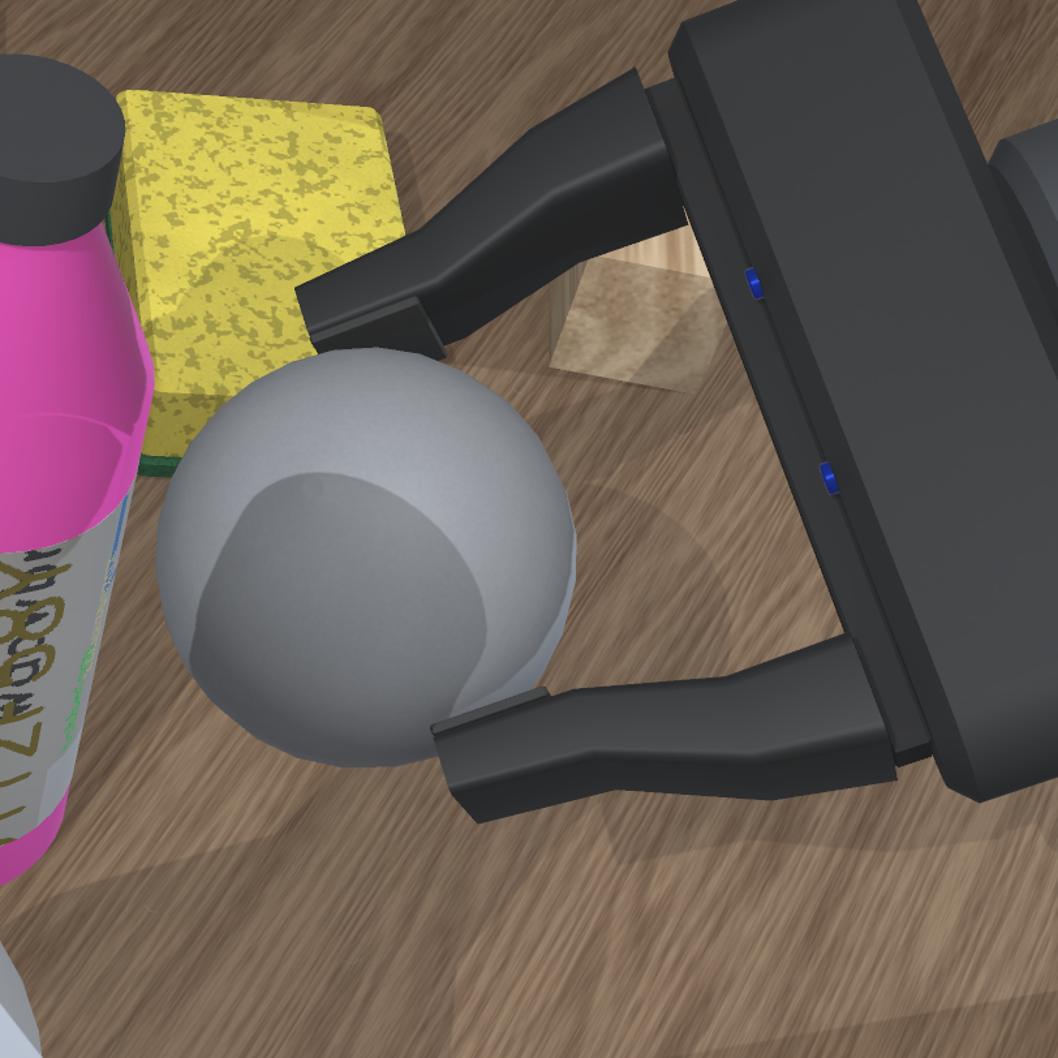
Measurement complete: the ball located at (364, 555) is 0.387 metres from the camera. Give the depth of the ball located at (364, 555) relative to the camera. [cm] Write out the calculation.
Depth ≈ 38.7 cm (given)
No estimate is needed, so the answer is 38.7 cm.
